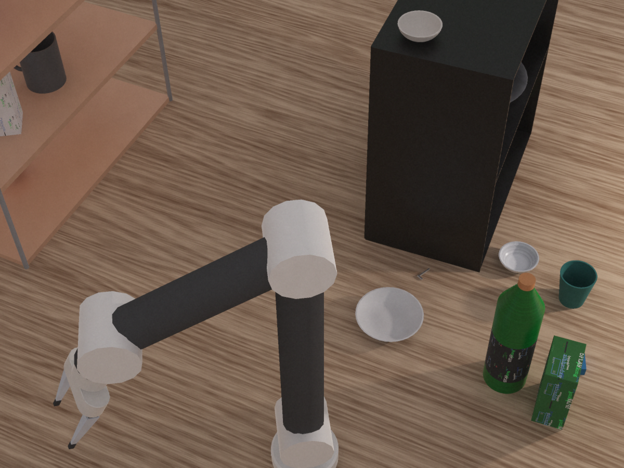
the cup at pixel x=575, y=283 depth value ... 210cm
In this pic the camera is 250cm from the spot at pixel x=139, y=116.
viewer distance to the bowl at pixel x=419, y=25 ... 185cm
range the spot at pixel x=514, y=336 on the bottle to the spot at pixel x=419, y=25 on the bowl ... 61cm
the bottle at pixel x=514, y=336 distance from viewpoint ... 180cm
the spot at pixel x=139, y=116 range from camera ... 250cm
